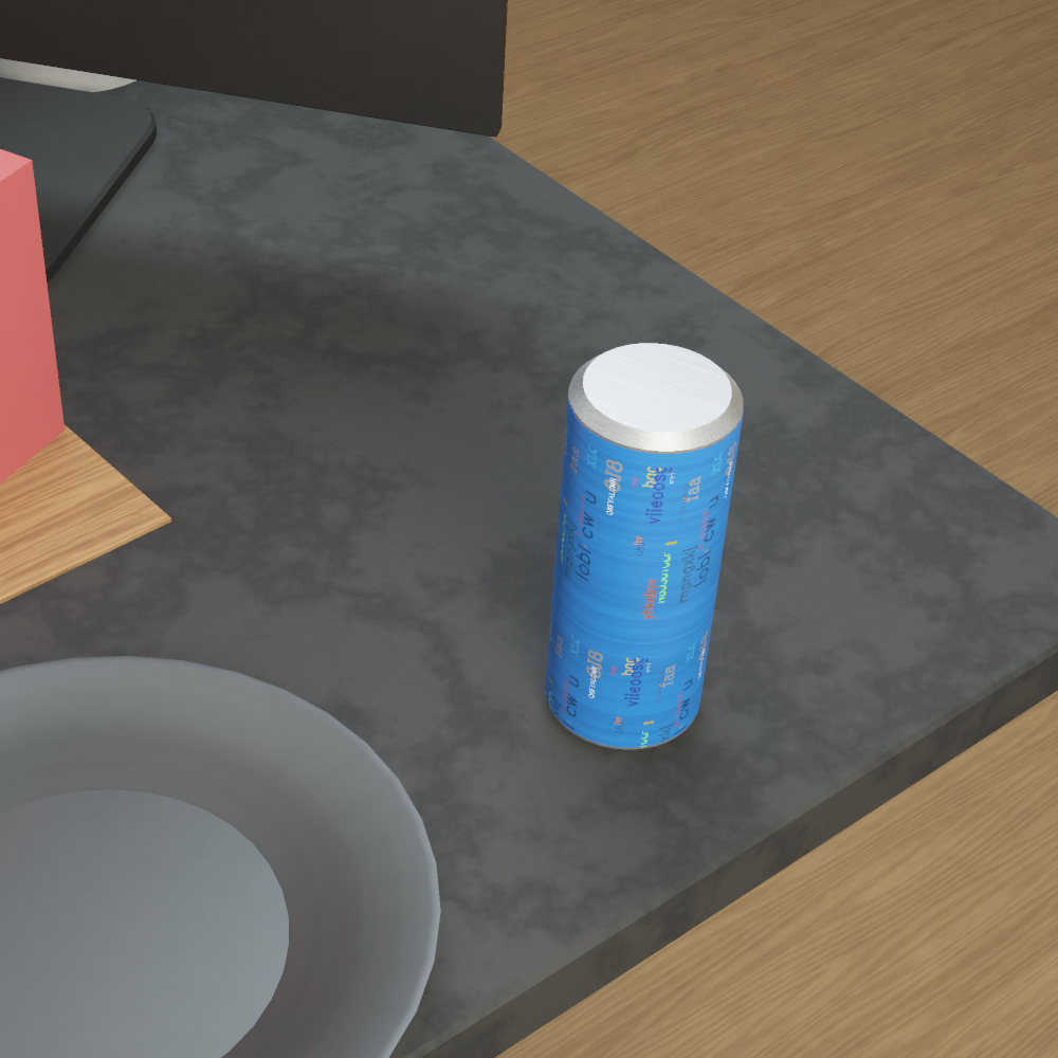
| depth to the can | 620 mm |
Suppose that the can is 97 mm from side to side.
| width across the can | 97 mm |
